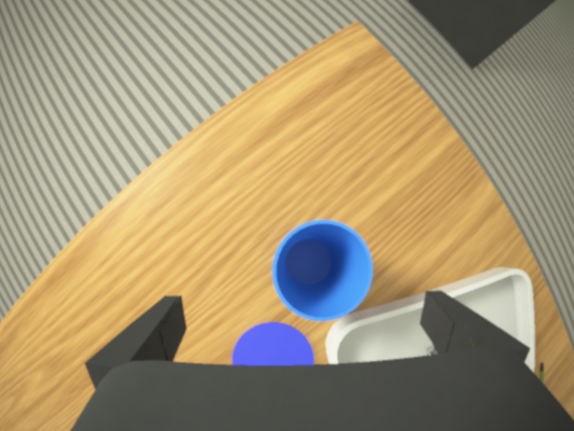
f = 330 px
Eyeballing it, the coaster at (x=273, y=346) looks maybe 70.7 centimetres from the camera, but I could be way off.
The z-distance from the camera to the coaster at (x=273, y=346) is 34.5 centimetres.
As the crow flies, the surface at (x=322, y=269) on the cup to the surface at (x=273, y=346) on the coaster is 10.3 centimetres.
